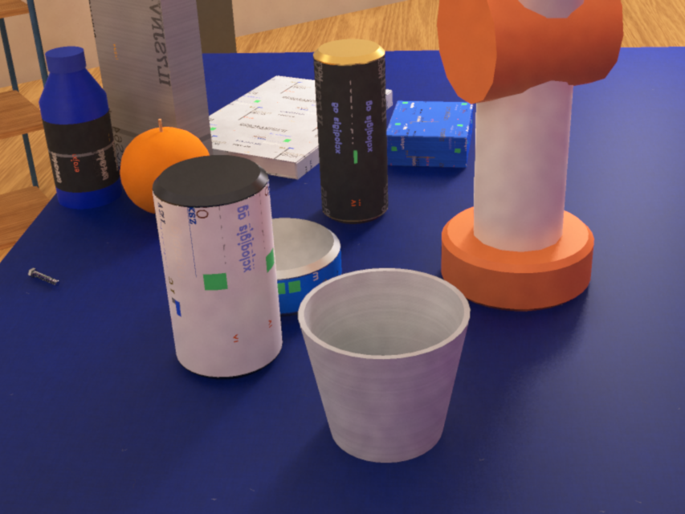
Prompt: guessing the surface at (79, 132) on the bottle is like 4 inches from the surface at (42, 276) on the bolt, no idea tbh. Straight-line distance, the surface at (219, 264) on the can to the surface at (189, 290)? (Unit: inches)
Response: 1 inch

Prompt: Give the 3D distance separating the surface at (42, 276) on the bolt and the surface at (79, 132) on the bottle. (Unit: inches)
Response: 5.4 inches

